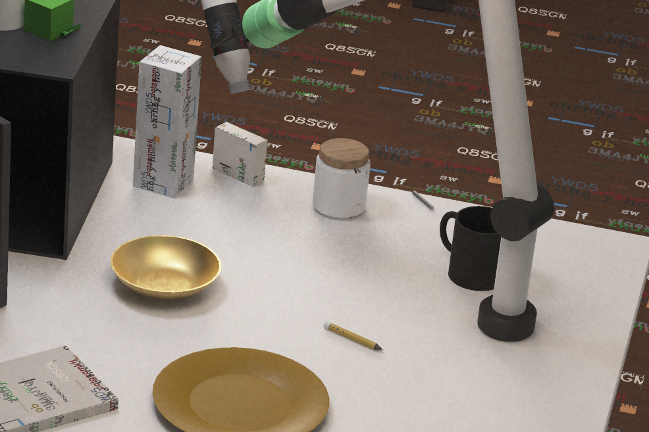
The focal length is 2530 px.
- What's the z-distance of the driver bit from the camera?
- 389 cm
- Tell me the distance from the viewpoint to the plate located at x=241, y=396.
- 339 cm
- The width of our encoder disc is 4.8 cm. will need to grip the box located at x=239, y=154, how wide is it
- 9 cm
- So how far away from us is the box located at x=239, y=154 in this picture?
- 389 cm
